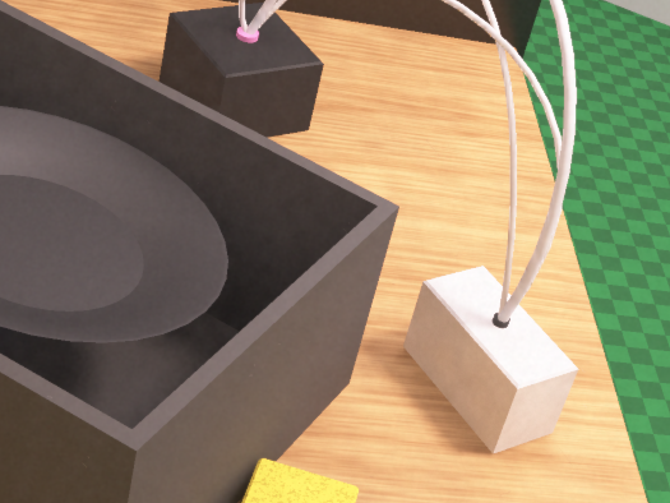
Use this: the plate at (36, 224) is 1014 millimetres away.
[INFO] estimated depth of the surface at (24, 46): 1127 millimetres.
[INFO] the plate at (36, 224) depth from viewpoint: 1014 millimetres.
